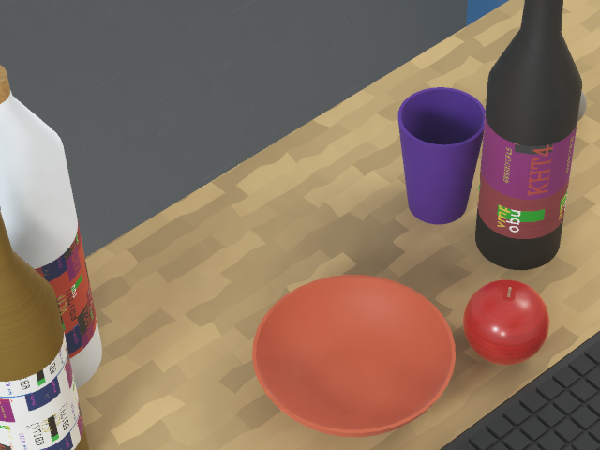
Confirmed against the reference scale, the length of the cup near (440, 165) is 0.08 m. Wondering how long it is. 0.08 m.
